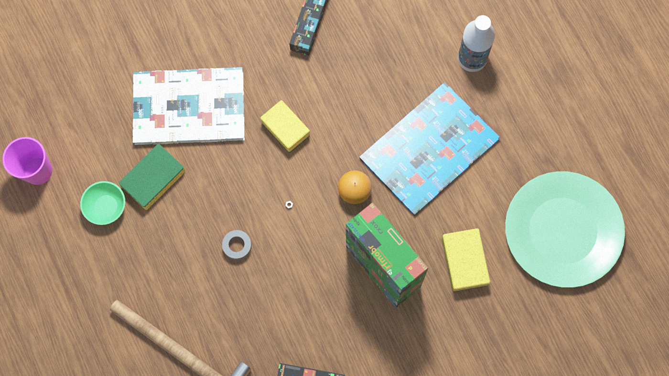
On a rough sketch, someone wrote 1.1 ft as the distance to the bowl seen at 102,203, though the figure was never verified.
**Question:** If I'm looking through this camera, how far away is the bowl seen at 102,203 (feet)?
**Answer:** 7.1 ft

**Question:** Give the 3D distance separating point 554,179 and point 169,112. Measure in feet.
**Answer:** 2.6 ft

